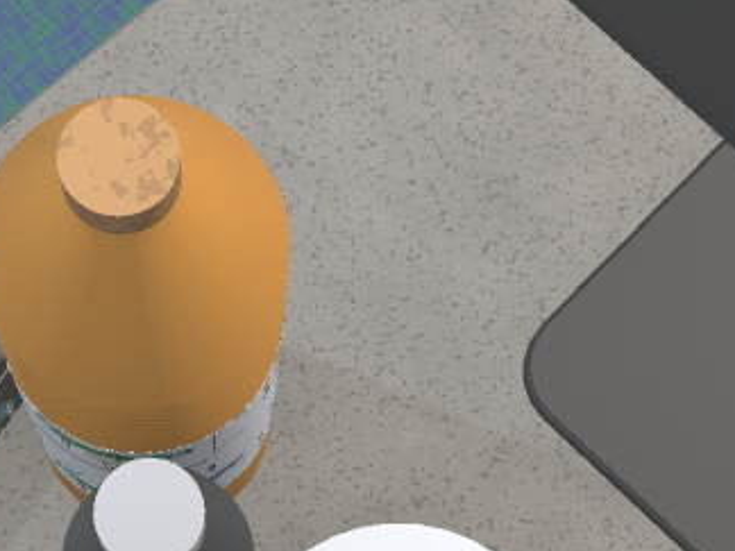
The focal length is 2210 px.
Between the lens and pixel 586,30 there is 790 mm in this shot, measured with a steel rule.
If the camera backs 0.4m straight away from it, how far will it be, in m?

1.19m

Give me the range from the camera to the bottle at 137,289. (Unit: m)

0.505m

